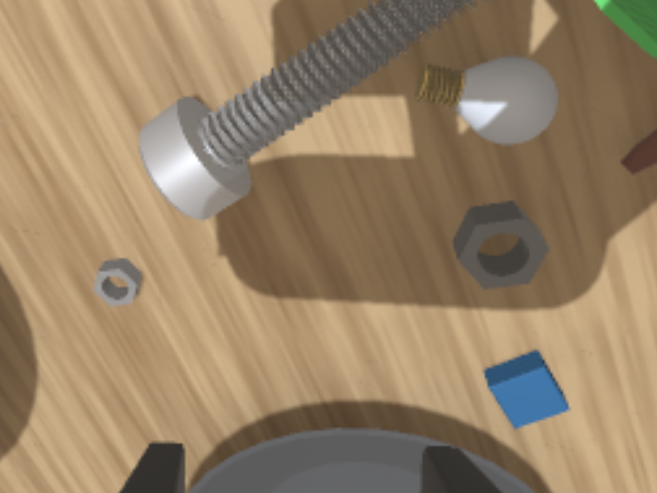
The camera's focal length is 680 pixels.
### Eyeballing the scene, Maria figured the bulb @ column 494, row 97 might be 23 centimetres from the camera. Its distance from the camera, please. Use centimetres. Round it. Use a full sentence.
The camera depth at the bulb @ column 494, row 97 is 20 centimetres.

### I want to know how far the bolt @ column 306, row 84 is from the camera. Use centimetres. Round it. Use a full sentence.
The camera depth at the bolt @ column 306, row 84 is 20 centimetres.

